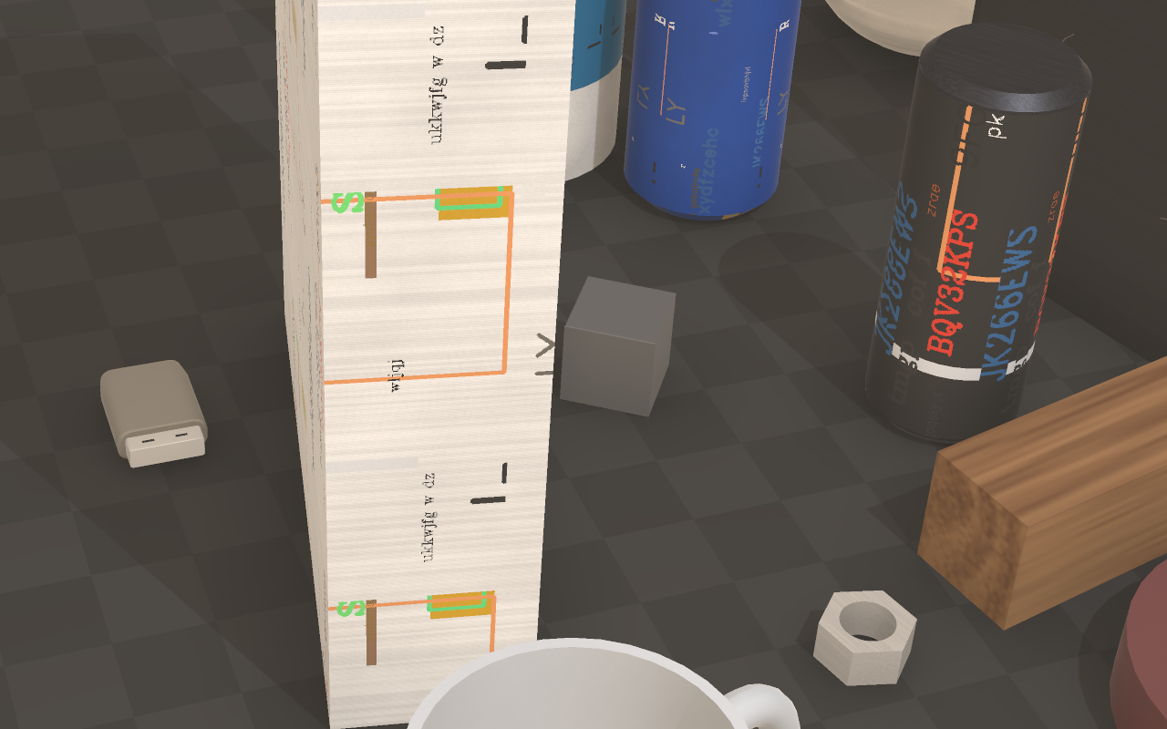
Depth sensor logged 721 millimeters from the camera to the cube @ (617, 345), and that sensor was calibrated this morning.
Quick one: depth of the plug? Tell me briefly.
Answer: That's 703 millimeters.
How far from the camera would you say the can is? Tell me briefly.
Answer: The depth is 678 millimeters.
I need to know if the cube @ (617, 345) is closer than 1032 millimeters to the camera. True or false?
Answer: True
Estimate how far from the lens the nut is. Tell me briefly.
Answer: 653 millimeters.
